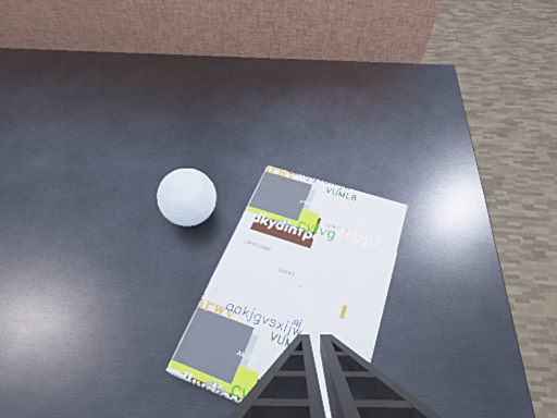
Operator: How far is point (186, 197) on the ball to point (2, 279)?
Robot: 19.7 cm.
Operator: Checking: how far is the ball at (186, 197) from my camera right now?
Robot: 36.5 cm.
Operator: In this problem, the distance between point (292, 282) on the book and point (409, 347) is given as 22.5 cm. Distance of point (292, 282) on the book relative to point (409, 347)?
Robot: 22.5 cm.
